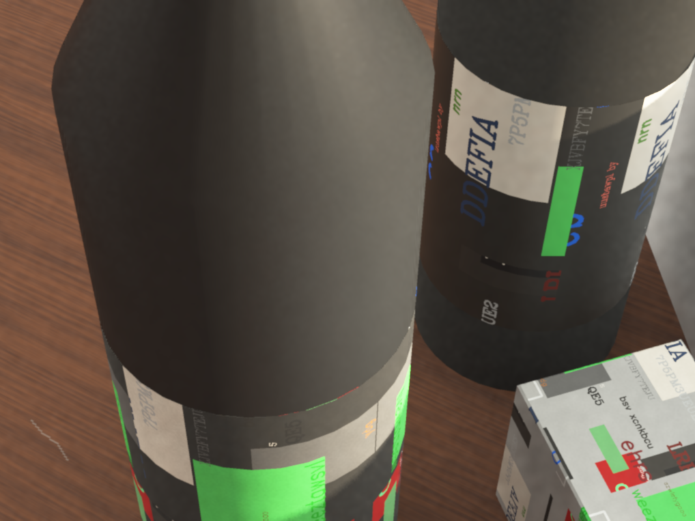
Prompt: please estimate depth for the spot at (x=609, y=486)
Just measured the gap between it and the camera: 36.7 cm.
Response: 36.7 cm, going by the figure you gave.

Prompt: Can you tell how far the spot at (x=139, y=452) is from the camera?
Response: The camera is 33.1 cm from the spot at (x=139, y=452).

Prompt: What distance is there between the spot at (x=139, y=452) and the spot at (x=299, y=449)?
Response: 5 cm

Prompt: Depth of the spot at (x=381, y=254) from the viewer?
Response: 26.9 cm.

